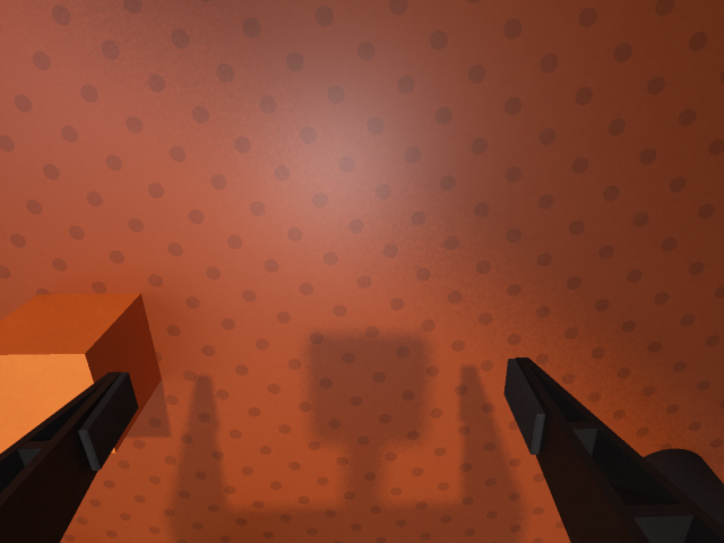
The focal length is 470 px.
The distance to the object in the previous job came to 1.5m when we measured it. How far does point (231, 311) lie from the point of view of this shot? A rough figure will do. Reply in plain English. Looks like 0.15m.
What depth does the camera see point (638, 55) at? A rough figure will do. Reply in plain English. 0.12m from the camera.
